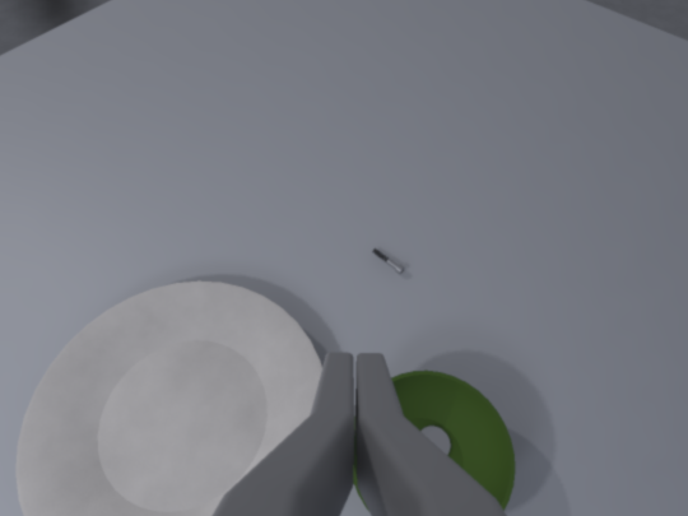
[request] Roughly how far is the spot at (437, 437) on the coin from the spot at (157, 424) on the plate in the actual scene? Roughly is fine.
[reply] 20 cm
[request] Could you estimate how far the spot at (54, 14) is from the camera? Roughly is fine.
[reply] 208 cm
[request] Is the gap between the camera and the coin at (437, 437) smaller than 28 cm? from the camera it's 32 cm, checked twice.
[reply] No
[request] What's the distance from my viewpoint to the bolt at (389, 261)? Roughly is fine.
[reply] 40 cm
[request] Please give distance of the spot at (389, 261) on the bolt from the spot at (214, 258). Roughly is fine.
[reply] 16 cm
